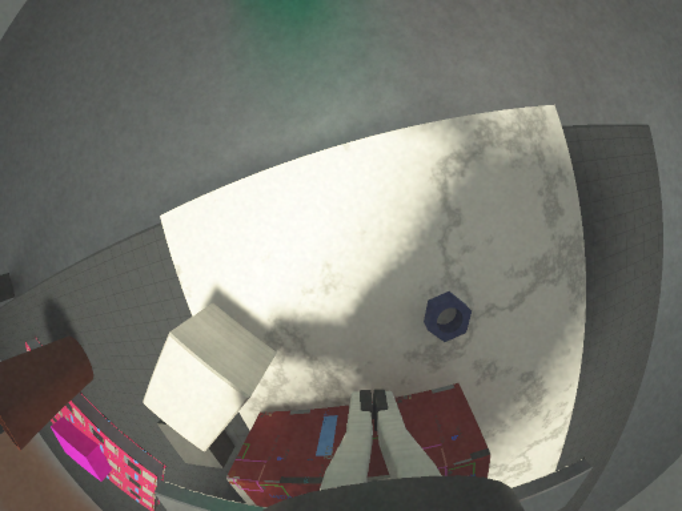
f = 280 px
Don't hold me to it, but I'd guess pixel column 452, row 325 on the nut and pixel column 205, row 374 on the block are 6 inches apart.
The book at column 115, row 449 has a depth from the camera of 6 inches.
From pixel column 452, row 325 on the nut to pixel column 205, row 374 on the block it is 4 inches.
